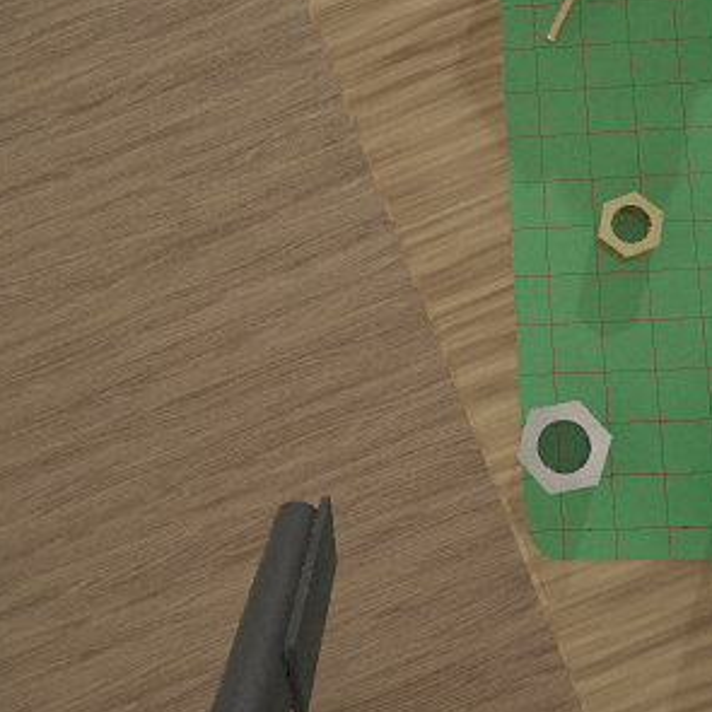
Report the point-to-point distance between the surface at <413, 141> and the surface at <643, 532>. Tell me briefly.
About 15 cm apart.

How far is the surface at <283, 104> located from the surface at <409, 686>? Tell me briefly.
Somewhere around 70.9 cm.

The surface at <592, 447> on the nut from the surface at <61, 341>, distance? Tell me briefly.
They're about 86.5 cm apart.

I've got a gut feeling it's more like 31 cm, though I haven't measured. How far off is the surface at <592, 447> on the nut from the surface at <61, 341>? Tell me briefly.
The distance is about 86.5 cm.

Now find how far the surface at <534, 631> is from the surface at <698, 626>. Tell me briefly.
I get 65 cm.

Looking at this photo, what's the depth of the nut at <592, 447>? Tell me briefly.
Depth: 21.7 cm.

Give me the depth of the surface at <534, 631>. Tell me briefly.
Estimated at 82.3 cm.

